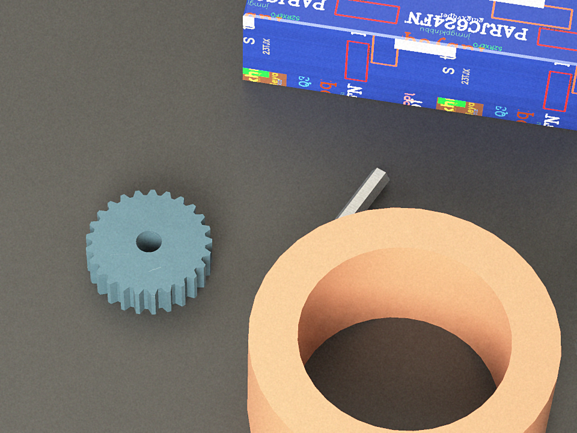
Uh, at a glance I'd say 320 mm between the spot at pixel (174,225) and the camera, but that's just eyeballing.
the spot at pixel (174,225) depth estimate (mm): 947
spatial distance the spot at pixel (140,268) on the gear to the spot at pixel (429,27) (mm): 148
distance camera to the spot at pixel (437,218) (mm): 910
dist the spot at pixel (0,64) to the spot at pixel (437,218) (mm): 206
